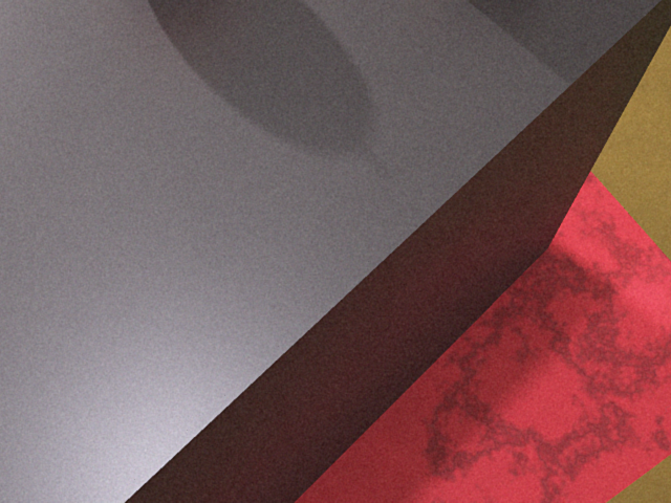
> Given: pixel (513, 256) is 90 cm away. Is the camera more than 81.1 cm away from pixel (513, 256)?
Yep
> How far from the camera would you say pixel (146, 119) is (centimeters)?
The depth of pixel (146, 119) is 57.3 cm.
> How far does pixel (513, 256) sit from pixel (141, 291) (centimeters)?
Pixel (141, 291) and pixel (513, 256) are 45.6 cm apart.
